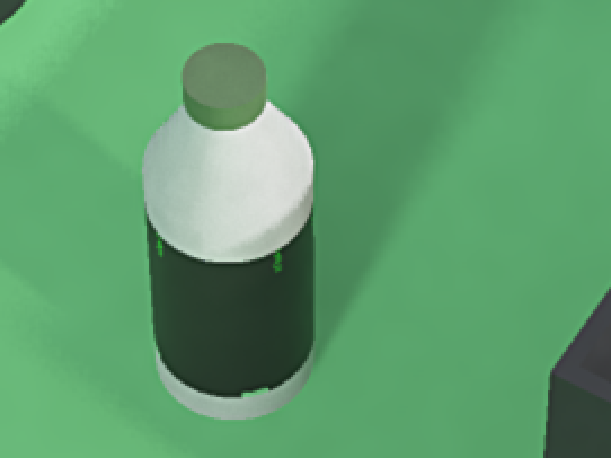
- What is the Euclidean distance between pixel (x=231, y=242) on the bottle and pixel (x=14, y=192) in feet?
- About 0.6 ft, straight-line.
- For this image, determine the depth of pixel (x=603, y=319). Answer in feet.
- I'd estimate 4 ft.
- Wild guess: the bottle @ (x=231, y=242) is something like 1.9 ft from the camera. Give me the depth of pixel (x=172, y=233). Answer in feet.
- 4.6 ft.
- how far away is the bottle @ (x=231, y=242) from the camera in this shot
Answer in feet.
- The depth is 4.5 ft.
